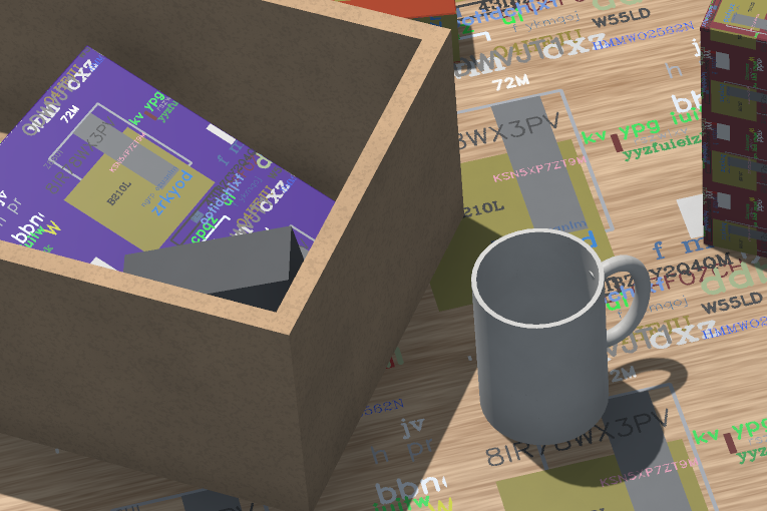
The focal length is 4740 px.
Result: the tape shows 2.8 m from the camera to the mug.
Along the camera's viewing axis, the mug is 2.8 m out.
